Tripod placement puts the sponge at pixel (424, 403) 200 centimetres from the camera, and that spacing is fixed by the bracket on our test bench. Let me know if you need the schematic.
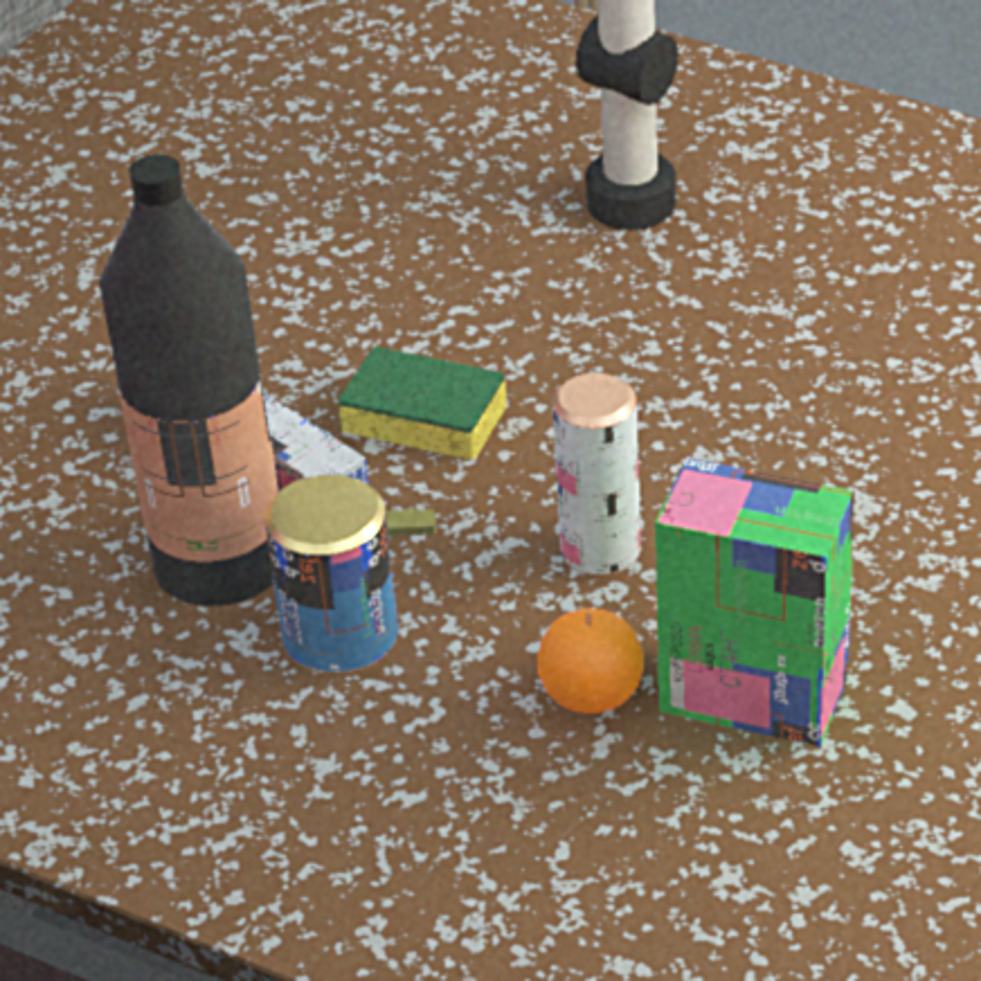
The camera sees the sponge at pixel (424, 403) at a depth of 200 centimetres.
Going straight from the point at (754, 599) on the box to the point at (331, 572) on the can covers 27 centimetres.
